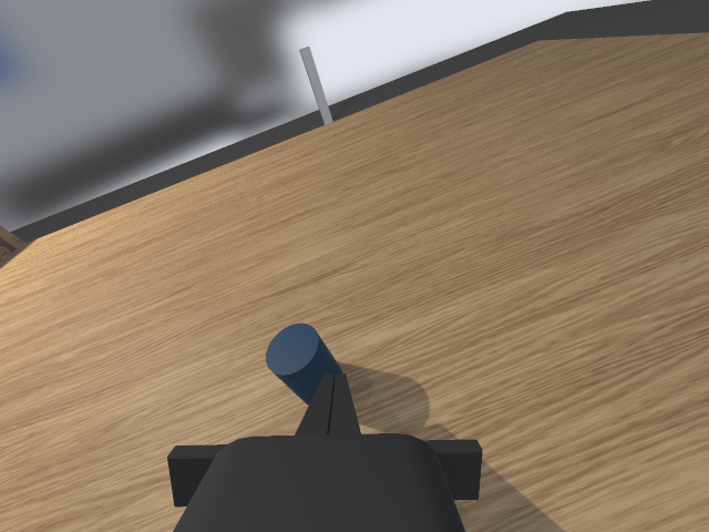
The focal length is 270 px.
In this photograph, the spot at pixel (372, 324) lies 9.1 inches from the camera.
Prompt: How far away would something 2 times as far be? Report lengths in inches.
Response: 18.2 inches

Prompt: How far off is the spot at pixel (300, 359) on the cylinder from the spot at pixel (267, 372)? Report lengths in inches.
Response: 3.2 inches

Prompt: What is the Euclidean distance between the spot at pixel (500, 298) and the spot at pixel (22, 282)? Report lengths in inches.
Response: 33.7 inches

